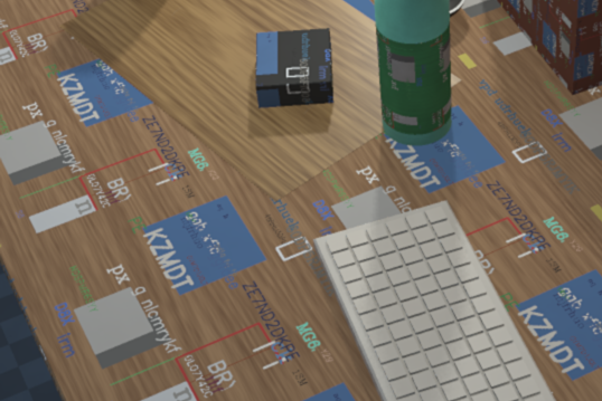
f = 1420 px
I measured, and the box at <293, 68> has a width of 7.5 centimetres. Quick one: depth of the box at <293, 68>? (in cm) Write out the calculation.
Real span ≈ 7.5 cm (from the question)
Endpoints: (256, 70), (331, 65)
Span in pixels = √((331 - 256)² + (70 - 65)²) = 75 px
Depth = focal length · real span / span in pixels = 1420 · 7.5 / 75 = 142.0 cm
